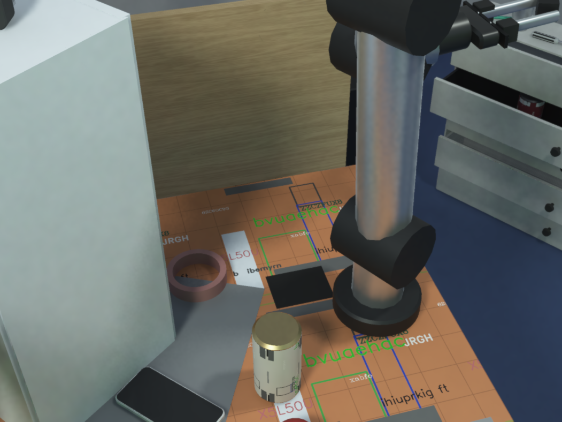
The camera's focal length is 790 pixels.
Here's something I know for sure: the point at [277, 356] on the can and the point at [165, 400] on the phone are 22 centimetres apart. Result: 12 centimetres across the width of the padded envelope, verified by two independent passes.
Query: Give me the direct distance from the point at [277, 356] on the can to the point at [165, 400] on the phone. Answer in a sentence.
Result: Between the point at [277, 356] on the can and the point at [165, 400] on the phone, the distance is 22 centimetres.
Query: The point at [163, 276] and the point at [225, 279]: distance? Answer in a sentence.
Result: The segment joining the point at [163, 276] and the point at [225, 279] has a length of 22.9 centimetres.
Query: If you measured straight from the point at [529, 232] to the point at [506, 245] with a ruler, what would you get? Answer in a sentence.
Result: Taking depth into account, the point at [529, 232] and the point at [506, 245] are 11.2 centimetres apart.
